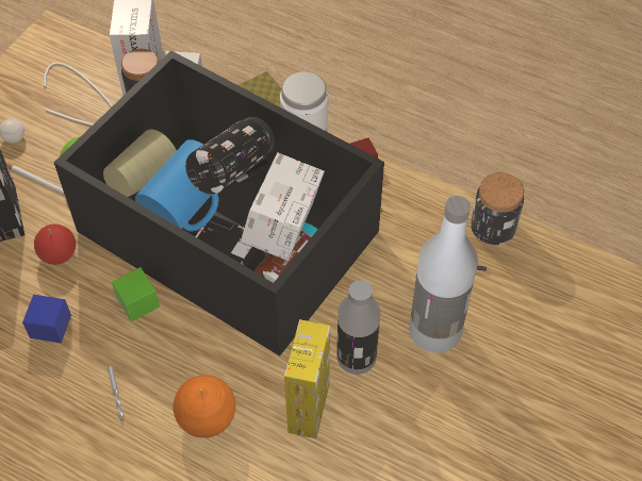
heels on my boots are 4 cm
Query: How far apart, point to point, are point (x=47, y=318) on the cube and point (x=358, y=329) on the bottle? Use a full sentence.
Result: The straight-line distance between point (x=47, y=318) on the cube and point (x=358, y=329) on the bottle is 44 cm.
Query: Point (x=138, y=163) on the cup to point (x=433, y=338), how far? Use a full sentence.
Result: A string stretched from point (x=138, y=163) on the cup to point (x=433, y=338) would measure 50 cm.
